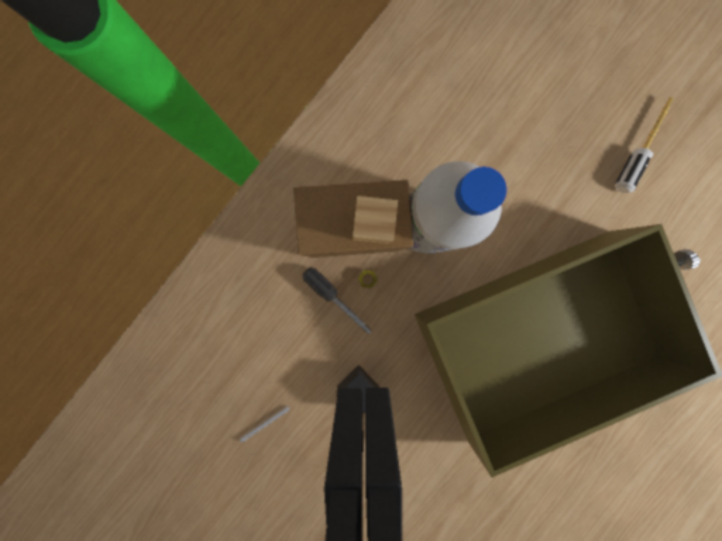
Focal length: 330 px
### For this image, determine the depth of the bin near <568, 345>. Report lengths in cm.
38.1cm

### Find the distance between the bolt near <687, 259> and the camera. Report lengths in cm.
36.9cm

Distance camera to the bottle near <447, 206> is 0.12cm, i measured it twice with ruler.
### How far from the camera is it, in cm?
That 0.12cm doesn't fit this picture. I'd estimate 23.7cm.

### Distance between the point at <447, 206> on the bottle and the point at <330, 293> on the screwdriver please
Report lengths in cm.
17.1cm

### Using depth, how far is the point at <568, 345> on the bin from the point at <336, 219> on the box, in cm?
31.1cm

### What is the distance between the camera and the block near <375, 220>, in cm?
24.7cm

